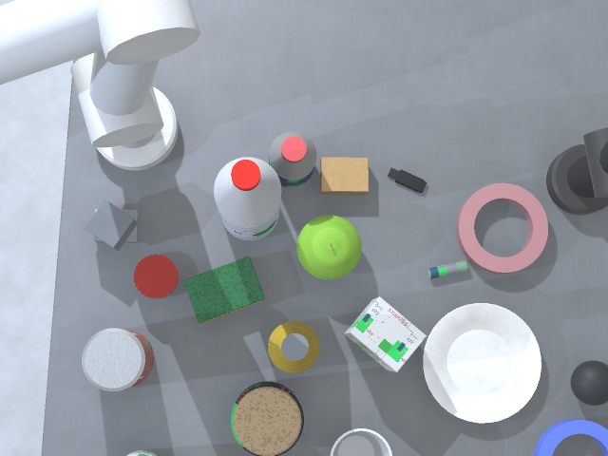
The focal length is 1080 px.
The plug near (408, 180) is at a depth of 139.6 cm.
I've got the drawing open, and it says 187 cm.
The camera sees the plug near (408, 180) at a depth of 187 cm.
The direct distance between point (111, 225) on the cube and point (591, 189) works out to 78.7 cm.
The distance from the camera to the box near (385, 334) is 171.7 cm.
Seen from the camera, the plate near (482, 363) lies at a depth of 184.4 cm.
